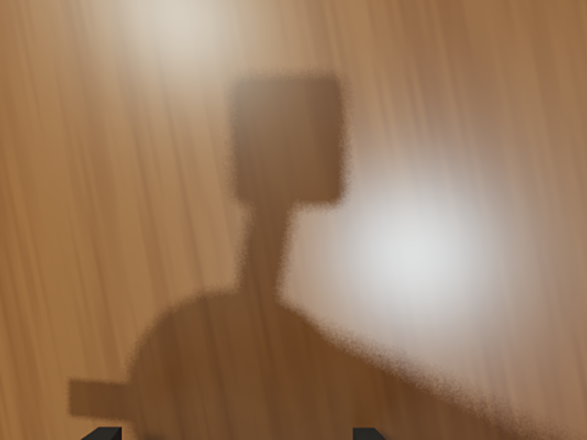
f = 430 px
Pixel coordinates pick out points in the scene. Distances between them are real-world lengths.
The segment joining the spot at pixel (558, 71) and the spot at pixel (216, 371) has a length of 0.14m.
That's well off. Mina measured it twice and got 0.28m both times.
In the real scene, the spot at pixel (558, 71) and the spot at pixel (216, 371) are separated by 0.28m, point to point.
